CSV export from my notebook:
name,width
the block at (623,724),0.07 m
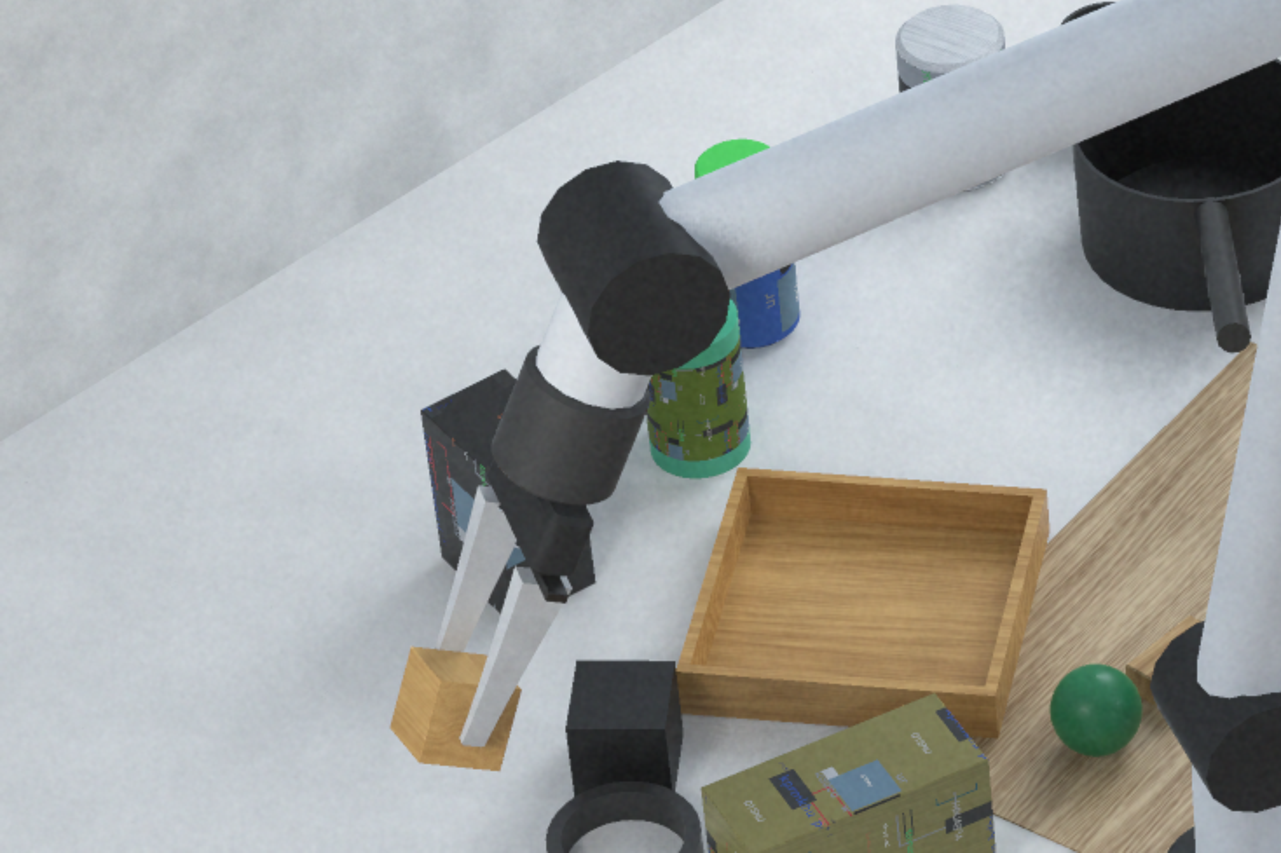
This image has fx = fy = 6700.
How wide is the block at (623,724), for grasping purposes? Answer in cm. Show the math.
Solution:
Physical size = 7.0 cm, as given
No estimate is needed, so the answer is 7.0 cm.
